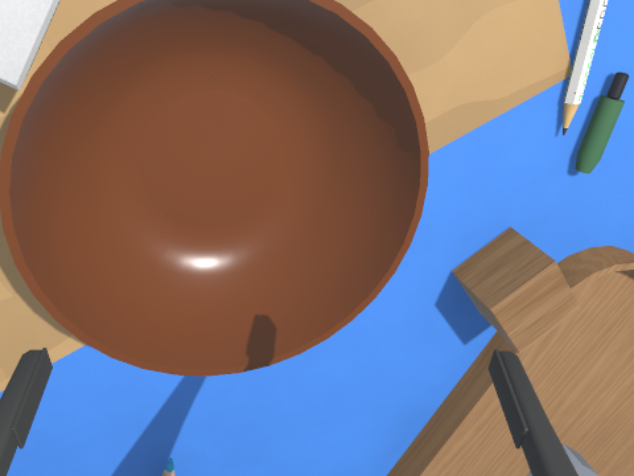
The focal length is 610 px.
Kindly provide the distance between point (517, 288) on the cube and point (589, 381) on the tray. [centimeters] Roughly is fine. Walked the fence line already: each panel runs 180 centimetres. My estimate is 13 centimetres.
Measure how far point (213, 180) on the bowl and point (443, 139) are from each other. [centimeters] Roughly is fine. About 10 centimetres apart.
